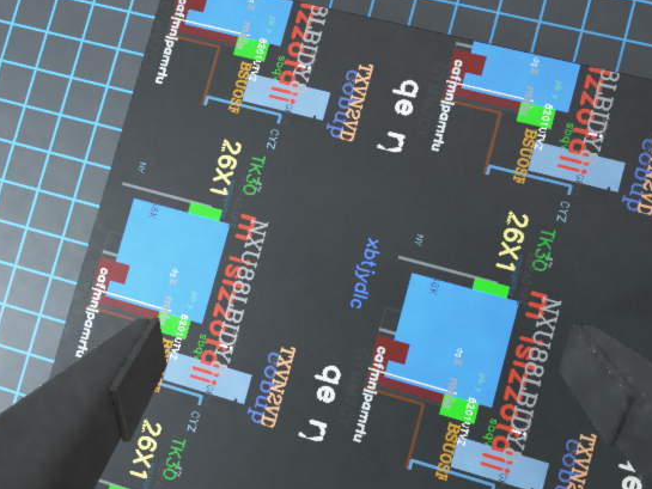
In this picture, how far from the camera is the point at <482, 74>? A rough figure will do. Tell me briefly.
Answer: About 16 cm.
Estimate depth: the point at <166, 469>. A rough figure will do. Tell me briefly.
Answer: The depth is 16 cm.
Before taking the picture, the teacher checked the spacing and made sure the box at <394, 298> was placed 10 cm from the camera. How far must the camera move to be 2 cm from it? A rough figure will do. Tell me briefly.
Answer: It works out to 8 cm.
